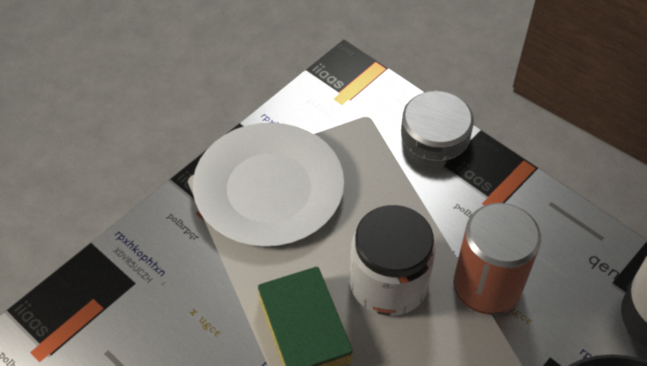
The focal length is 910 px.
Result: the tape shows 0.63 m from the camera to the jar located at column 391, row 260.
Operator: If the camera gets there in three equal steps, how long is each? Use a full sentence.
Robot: That would be 0.21 m.
